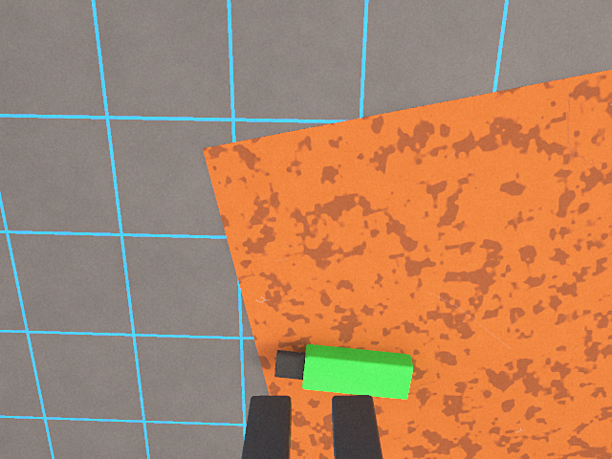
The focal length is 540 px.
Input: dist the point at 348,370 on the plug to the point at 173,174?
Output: About 88mm.
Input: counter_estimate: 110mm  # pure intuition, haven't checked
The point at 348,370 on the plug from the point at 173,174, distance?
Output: About 88mm.
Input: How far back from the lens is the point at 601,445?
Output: About 205mm.
